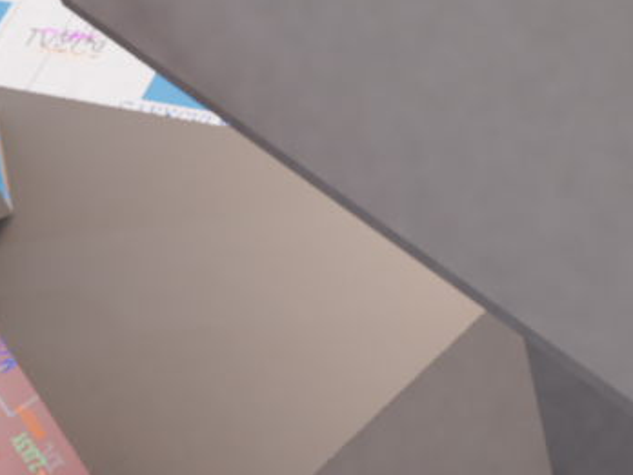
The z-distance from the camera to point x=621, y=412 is 55 cm.
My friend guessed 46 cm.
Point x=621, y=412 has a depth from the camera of 55 cm.
